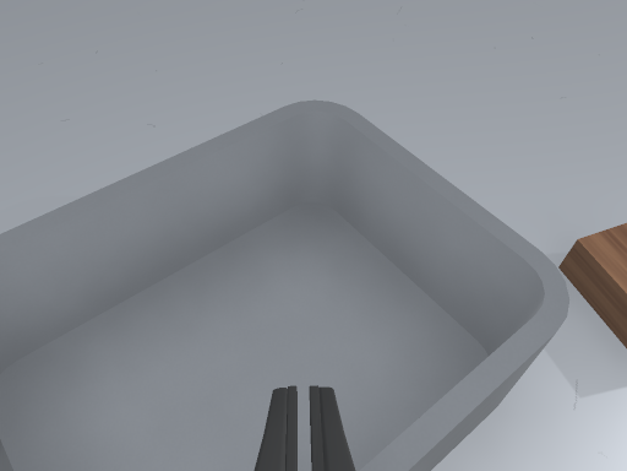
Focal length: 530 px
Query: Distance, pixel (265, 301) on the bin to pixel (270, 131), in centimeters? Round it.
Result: approx 7 centimeters
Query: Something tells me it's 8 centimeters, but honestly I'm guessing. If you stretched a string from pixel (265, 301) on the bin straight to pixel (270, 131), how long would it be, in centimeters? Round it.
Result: 7 centimeters or so.
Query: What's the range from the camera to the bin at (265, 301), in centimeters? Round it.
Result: 21 centimeters or so.
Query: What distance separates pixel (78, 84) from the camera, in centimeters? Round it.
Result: 30 centimeters or so.
